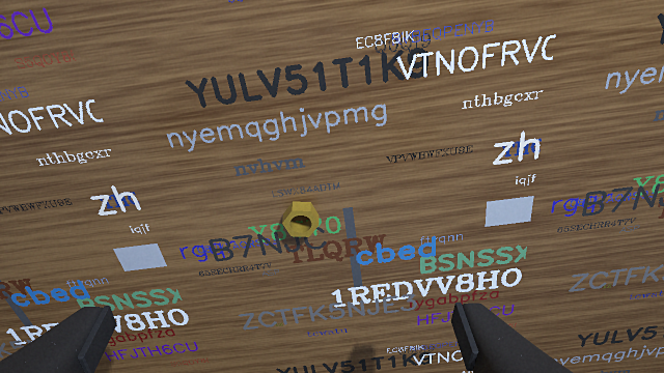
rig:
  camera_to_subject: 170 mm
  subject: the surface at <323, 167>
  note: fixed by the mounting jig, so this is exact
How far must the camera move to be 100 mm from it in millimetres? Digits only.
70
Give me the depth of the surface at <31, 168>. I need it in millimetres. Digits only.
166
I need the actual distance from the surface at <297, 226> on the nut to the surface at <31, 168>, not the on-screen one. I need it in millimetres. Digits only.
103
